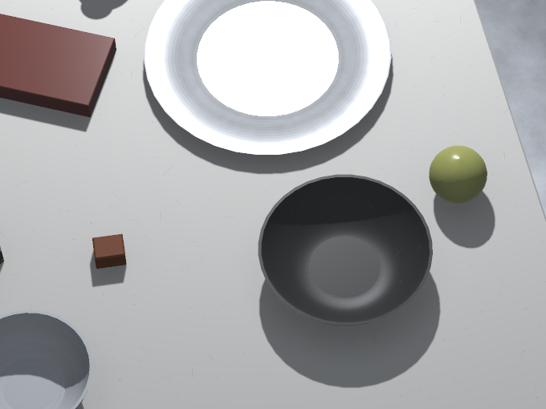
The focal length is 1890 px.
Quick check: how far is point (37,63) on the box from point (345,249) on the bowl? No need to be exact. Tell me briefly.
Somewhere around 37 cm.
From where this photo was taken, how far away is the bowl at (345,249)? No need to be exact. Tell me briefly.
I'd estimate 183 cm.
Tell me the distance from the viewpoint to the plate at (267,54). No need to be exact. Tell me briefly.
195 cm.
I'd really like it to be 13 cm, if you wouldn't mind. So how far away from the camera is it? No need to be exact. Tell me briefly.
Maybe 195 cm.
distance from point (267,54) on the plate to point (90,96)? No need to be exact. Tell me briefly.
Around 19 cm, point to point.
